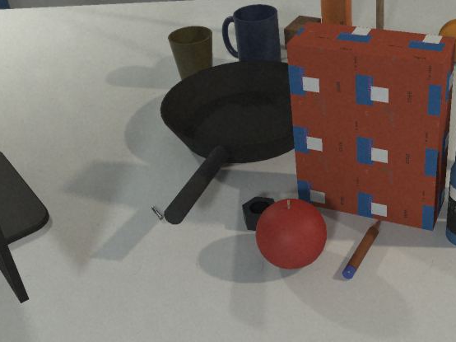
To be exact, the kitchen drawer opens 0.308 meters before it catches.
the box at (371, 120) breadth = 0.172 meters
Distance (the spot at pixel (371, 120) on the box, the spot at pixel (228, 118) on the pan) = 0.333 meters
